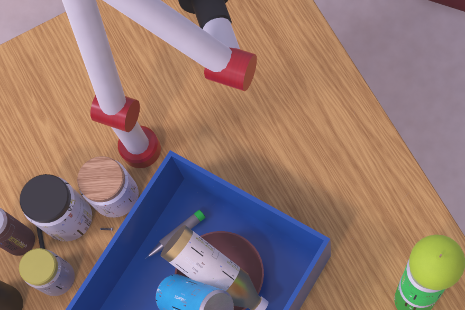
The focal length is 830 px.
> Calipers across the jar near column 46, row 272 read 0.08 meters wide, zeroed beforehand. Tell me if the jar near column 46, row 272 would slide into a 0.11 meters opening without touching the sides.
Yes
